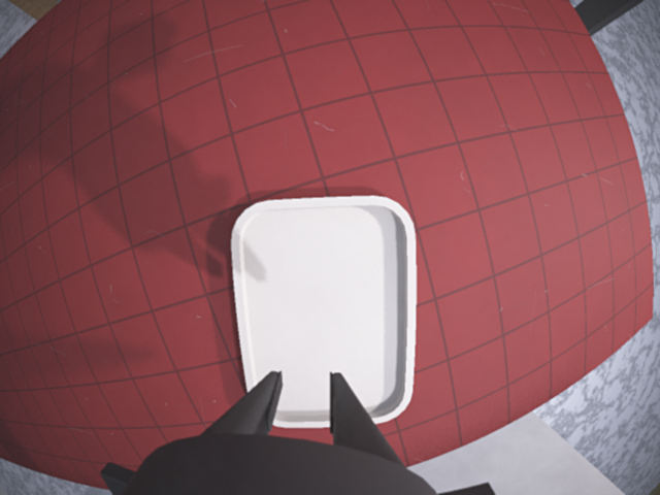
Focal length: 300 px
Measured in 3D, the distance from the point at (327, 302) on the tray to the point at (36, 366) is 321 millimetres.
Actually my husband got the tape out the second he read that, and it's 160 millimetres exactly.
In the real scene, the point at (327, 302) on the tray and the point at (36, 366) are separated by 160 millimetres, point to point.
